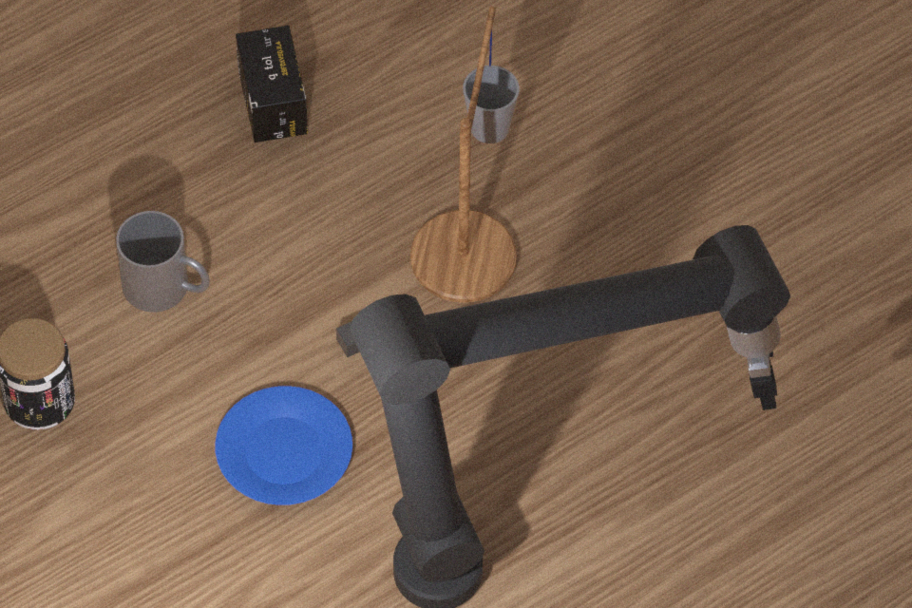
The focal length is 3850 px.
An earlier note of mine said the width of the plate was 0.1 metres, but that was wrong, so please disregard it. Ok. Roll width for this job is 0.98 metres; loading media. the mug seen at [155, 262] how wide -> about 0.09 metres
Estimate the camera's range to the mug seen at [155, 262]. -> about 4.81 metres
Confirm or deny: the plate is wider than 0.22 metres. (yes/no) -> no
